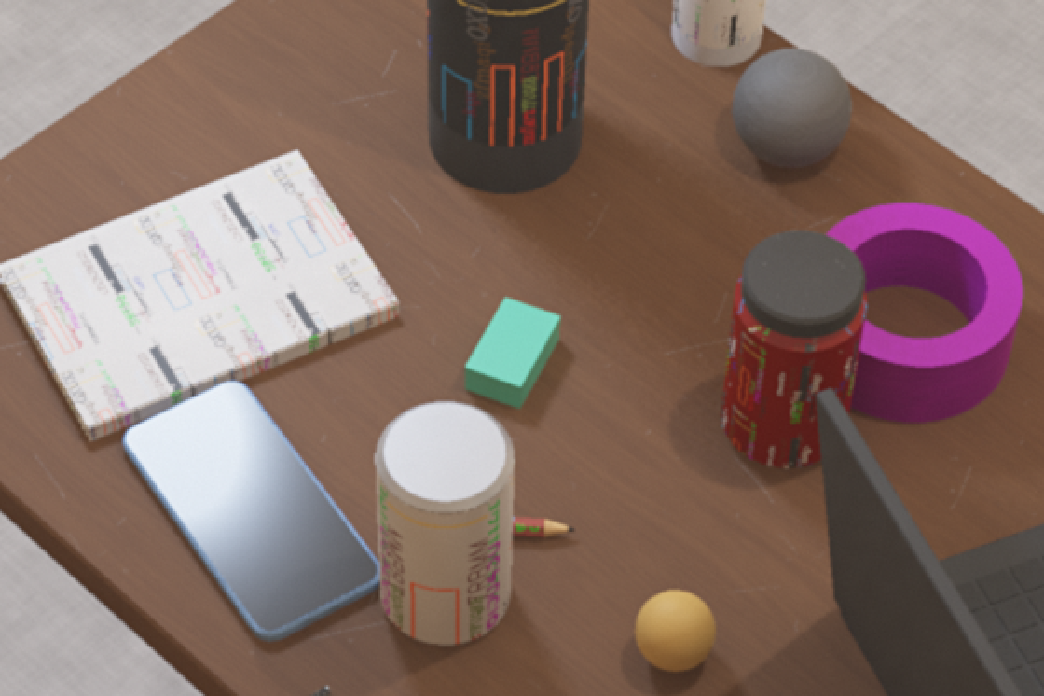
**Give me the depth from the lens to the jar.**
151 centimetres

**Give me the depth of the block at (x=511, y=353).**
162 centimetres

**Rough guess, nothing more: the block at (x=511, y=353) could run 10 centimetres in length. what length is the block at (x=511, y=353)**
6 centimetres

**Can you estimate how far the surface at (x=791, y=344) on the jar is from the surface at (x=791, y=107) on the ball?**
21 centimetres

